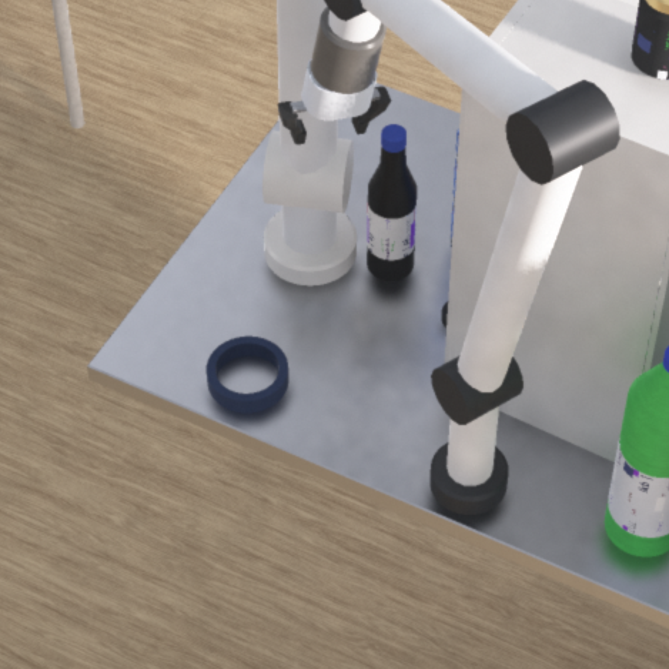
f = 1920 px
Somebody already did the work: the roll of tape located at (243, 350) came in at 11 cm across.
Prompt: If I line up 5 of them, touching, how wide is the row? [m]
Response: 0.55m

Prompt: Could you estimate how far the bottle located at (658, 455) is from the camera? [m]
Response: 2.34m

